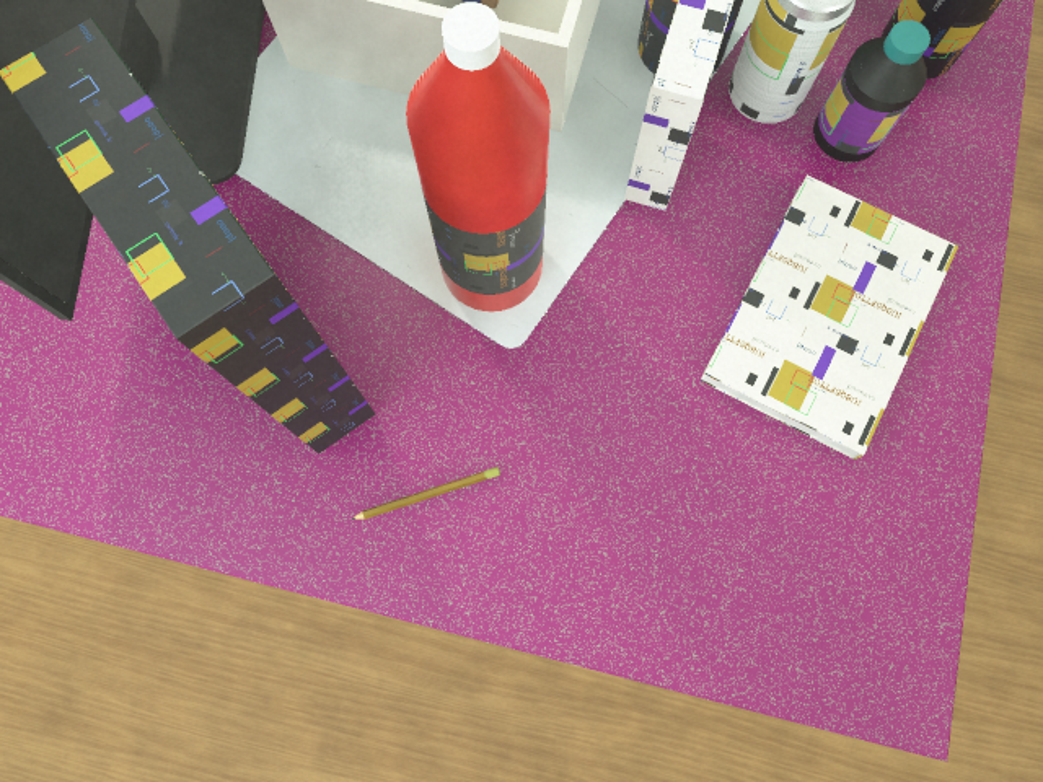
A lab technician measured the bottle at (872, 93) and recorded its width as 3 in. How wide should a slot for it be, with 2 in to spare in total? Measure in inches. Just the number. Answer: 5
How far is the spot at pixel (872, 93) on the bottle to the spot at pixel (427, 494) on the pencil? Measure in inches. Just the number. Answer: 25
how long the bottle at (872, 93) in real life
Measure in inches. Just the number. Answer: 7
